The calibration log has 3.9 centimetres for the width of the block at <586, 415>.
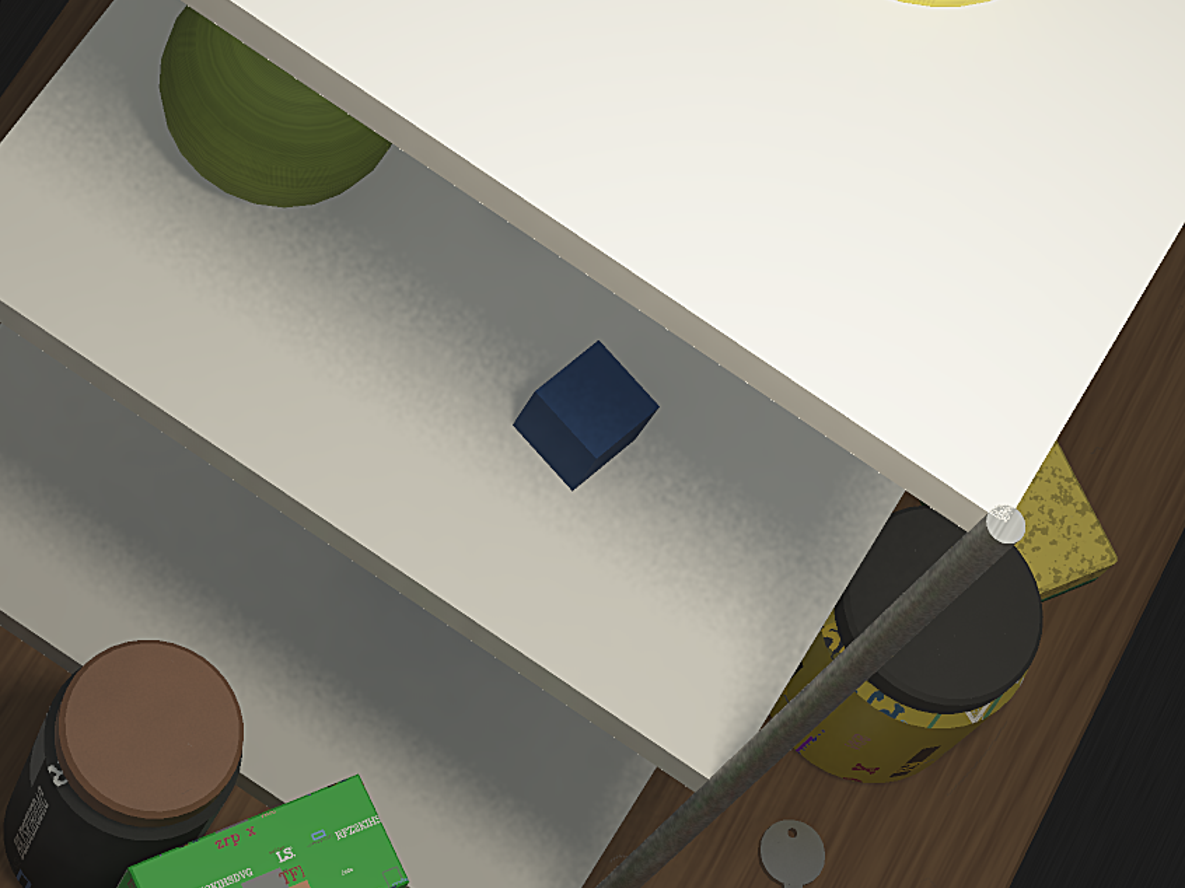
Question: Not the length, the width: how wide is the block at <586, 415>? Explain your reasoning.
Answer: Physical span ≈ 3.9 cm, as given
No estimate is needed, so the answer is 3.9 cm.
